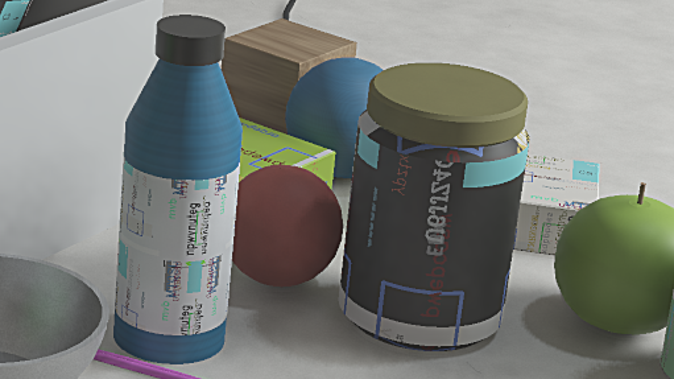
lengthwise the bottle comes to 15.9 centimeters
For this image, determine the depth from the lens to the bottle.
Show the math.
True size ≈ 15.9 cm (from the question)
Edges: (167, 364), (192, 14)
Size in pixels = √((192 - 167)² + (364 - 14)²) = 351 px
Focal length ≈ 1970 px
Distance from the camera = focal length · true size / size in pixels = 1970 · 15.9 / 351 = 89.2 cm
